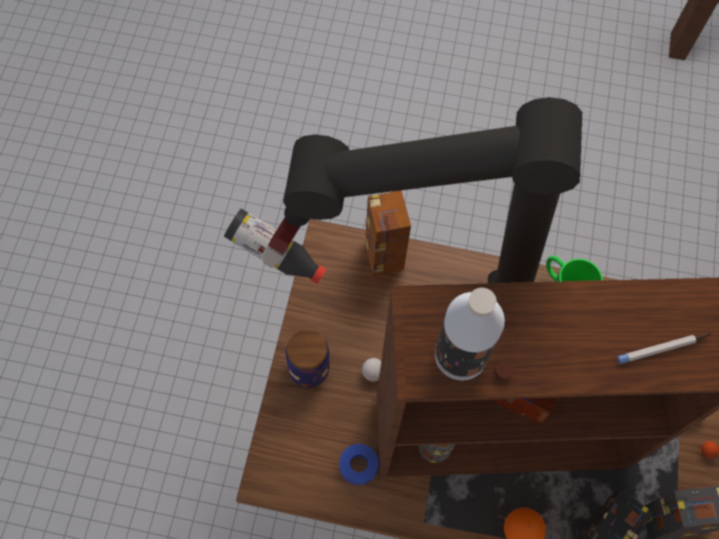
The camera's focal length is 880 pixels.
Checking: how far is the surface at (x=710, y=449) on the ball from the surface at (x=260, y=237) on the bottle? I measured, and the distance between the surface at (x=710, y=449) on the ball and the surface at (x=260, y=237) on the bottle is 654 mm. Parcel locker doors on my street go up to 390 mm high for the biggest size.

654 mm

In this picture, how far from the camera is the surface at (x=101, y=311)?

1908 mm from the camera.

